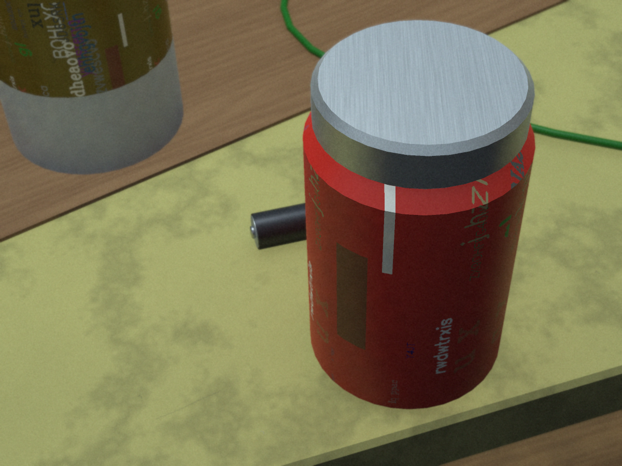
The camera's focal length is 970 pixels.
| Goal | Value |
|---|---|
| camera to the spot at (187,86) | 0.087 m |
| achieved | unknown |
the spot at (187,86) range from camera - 0.449 m
